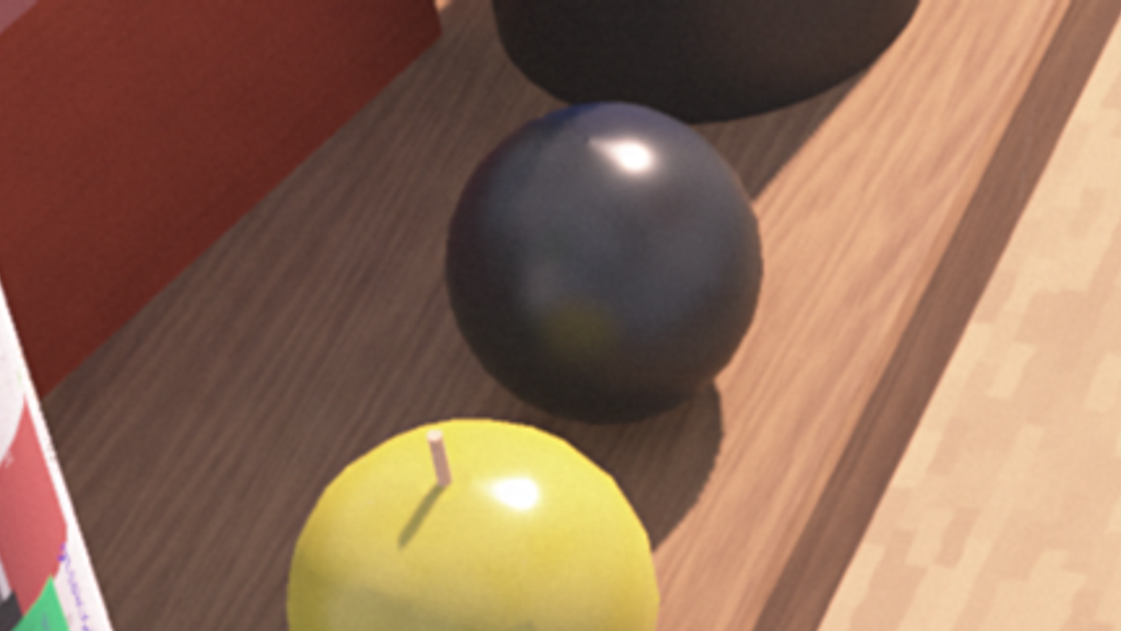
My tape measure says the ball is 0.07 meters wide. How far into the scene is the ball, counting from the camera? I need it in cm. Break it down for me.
Actual size = 7.0 cm (your figure)
Edge pixels: (491, 376), (716, 151)
Apparent size = √((716 - 491)² + (376 - 151)²) = 318 px
Focal length ≈ 4100 px
Depth = focal length · actual size / apparent size = 4100 · 7.0 / 318 = 90.3 cm
